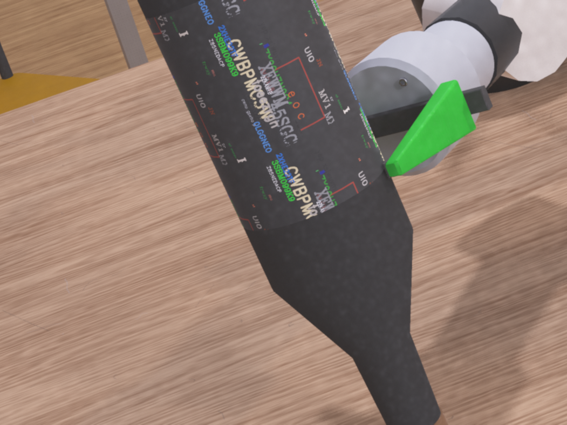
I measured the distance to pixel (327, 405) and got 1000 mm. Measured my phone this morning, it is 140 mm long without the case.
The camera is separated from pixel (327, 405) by 1000 mm.
